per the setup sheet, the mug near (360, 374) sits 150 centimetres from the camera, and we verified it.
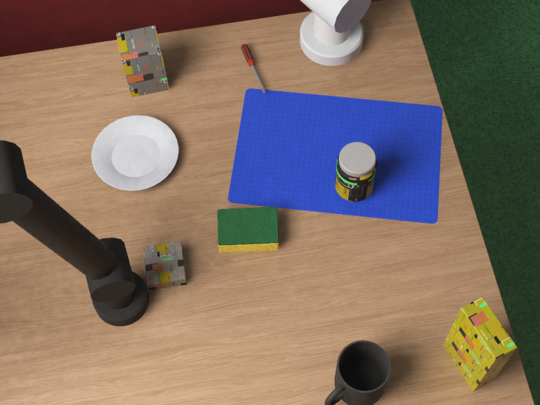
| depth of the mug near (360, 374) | 150 centimetres |
